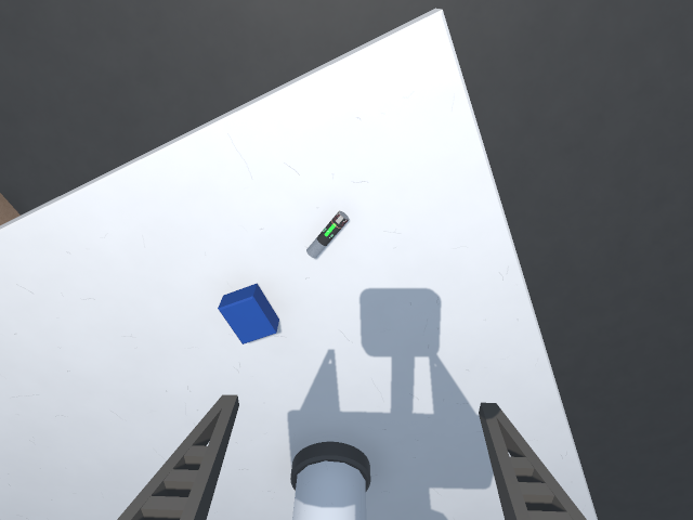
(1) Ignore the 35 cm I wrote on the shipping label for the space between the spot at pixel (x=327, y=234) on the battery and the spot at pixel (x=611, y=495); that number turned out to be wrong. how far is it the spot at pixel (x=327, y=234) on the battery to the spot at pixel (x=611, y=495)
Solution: Approximately 176.3 cm
